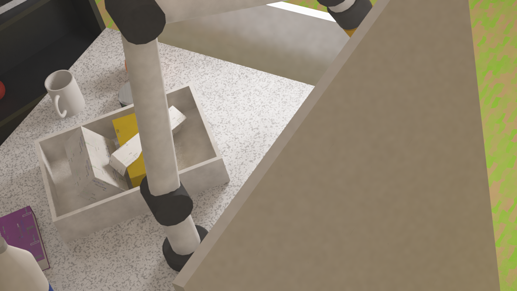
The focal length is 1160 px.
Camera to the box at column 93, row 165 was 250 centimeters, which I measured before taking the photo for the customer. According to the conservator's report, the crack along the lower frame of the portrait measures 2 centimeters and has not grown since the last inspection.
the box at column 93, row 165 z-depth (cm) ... 250
